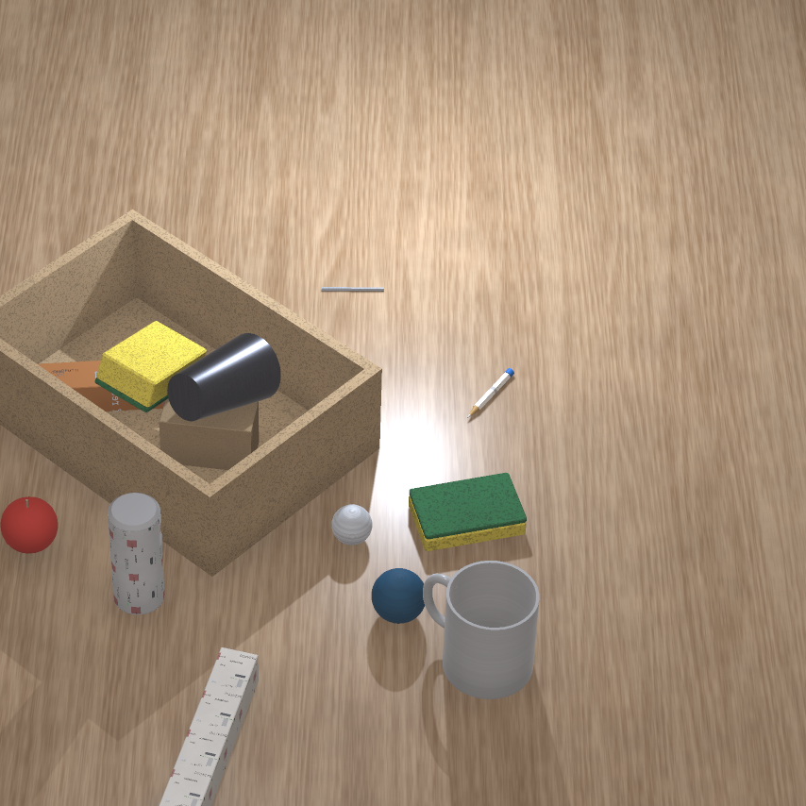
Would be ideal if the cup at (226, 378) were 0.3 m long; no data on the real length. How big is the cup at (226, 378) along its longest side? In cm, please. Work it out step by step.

Depth ≈ 297.1 cm
Edges: (168, 395), (276, 359)
Size in the image = √((276 - 168)² + (395 - 359)²) = 114 px
Focal length ≈ 2800 px
True size = depth × size in the image / focal length = 297.1 × 114 / 2800 = 12.1 cm
